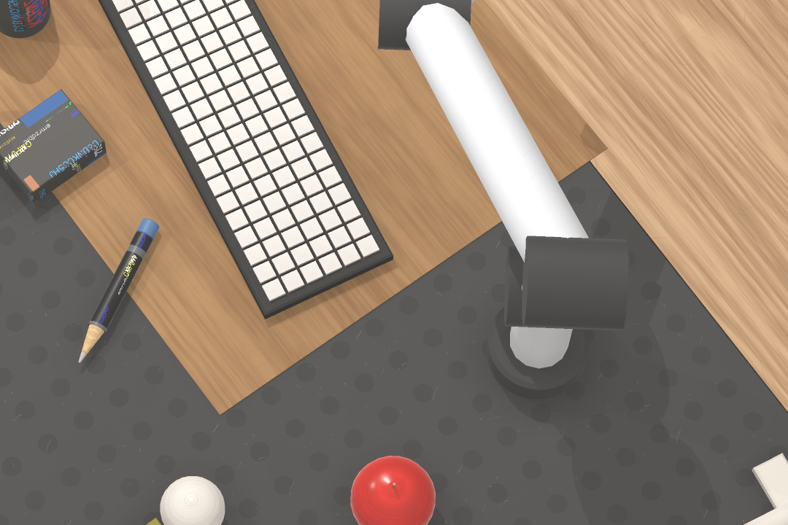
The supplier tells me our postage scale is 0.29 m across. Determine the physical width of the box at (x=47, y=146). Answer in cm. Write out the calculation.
Distance ~ 254.6 cm
Edges: (9, 173), (85, 119)
Size in pixels = sqrt((85 - 9)**2 + (173 - 119)**2) = 93 px
Focal length ~ 2780 px
True size = distance * size in pixels / focal length = 254.6 * 93 / 2780 = 8.5 cm
